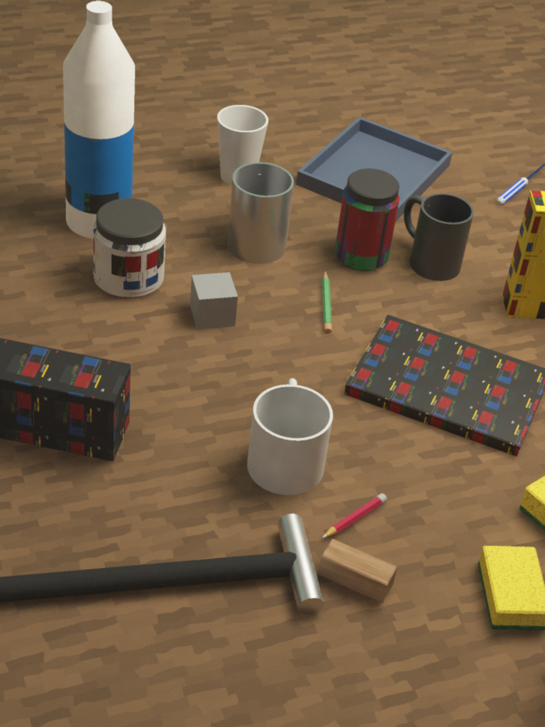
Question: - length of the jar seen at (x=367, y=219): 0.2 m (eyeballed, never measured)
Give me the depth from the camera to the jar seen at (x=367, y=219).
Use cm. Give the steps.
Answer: Physical span: about 13.3 cm
Opposite edges: (358, 270), (375, 169)
Span in pixels = sqrt((375 - 358)^2 + (270 - 169)^2) = 102 px
Focal length: about 1300 px
Distance = focal length * physical span / span in pixels = 1300 * 13.3 / 102 = 169.5 cm
